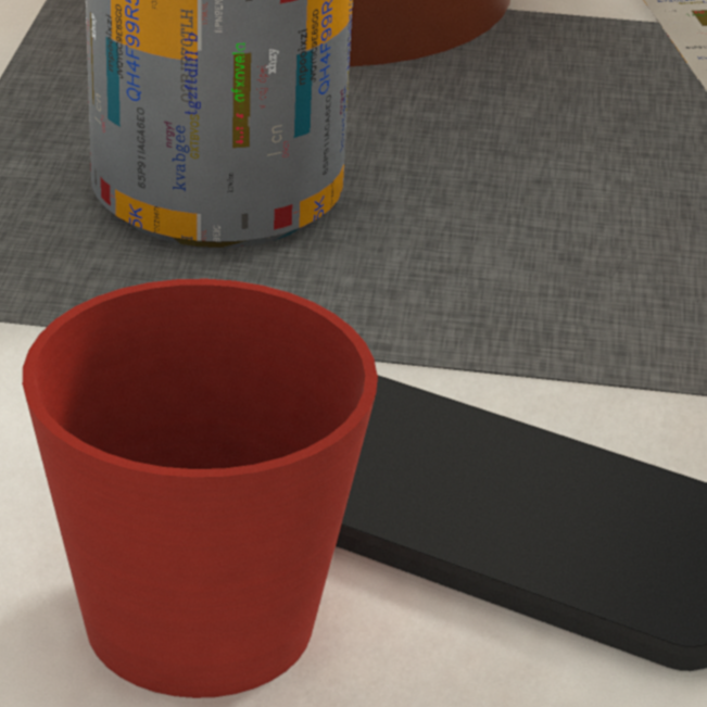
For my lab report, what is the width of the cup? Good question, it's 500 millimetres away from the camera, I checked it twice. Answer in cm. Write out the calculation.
Distance = 50.0 cm, as given
Edges: (57, 522), (362, 443)
Size in pixels = sqrt((362 - 57)**2 + (522 - 443)**2) = 315 px
Focal length ~ 2070 px
True size = distance * size in pixels / focal length = 50.0 * 315 / 2070 = 7.6 cm
